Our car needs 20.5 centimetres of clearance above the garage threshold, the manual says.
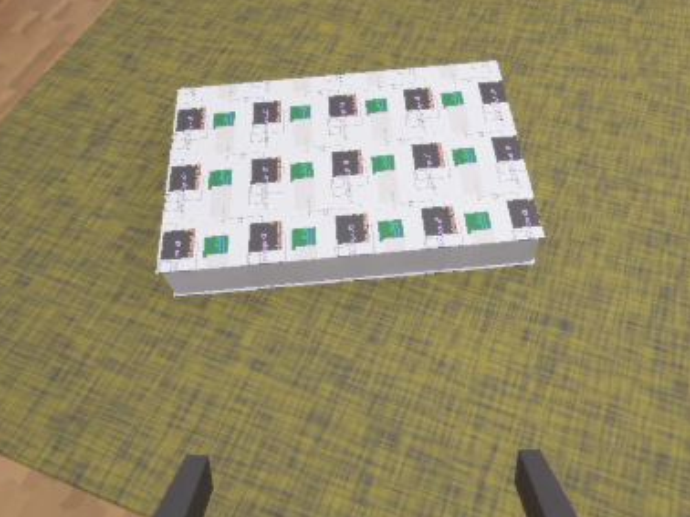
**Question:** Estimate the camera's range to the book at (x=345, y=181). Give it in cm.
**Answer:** 39.3

